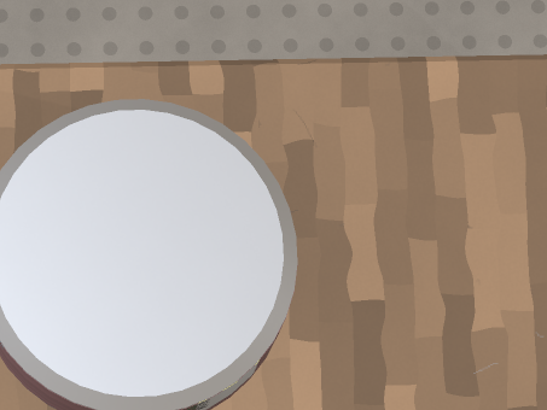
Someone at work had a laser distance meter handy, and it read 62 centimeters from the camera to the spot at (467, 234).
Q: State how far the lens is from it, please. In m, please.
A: 0.62 m
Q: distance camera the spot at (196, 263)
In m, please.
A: ~0.586 m
